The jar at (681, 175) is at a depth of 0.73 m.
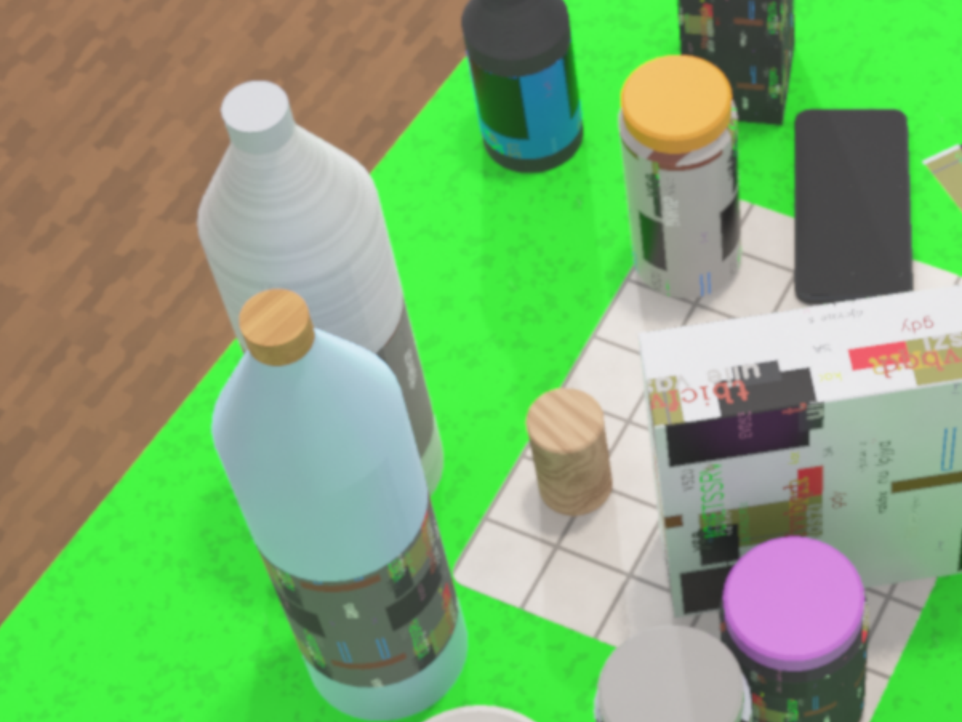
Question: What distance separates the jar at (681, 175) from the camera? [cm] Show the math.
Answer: Depth ≈ 73.0 cm (given)
So the depth is 73.0 cm.
